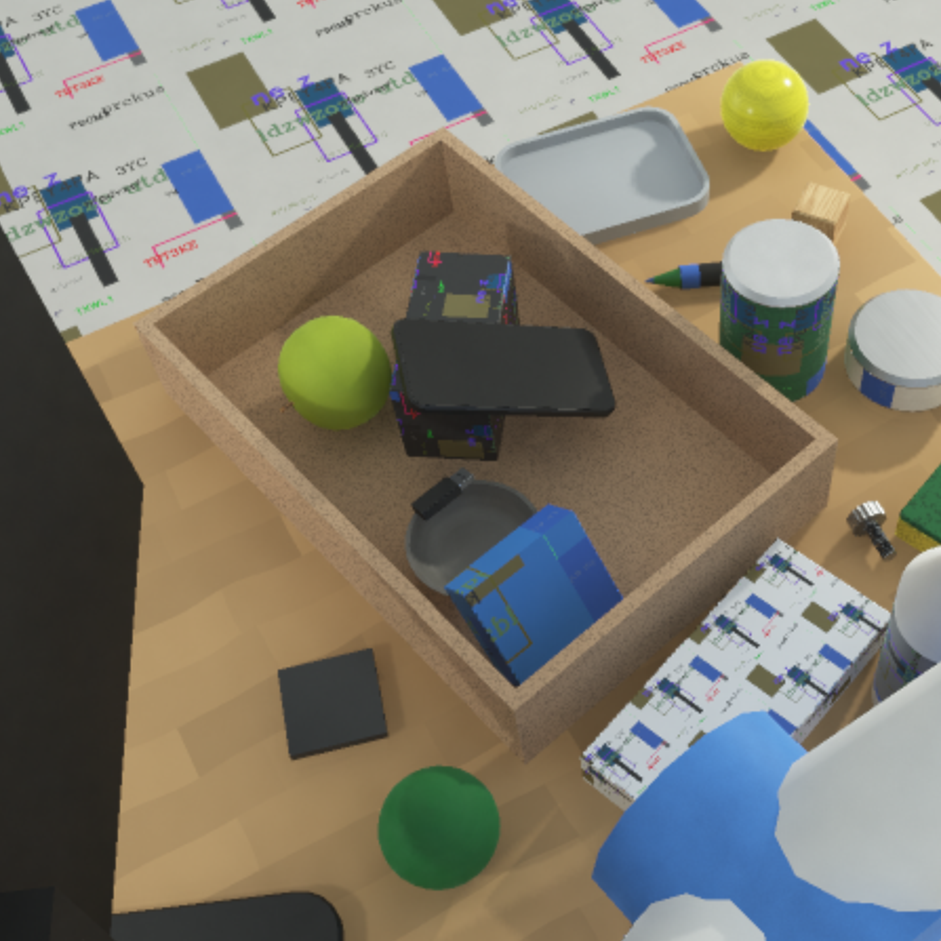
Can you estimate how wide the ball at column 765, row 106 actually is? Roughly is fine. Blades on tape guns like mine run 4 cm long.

approximately 6 cm

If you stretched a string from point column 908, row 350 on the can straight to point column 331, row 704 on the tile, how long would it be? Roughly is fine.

approximately 44 cm

